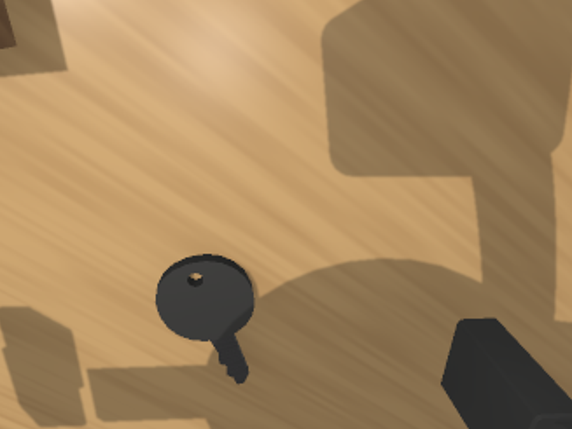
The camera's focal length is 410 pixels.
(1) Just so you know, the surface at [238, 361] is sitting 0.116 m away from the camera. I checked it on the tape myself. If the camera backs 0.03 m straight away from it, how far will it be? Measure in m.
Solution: 0.146
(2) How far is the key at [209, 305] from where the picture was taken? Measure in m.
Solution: 0.105
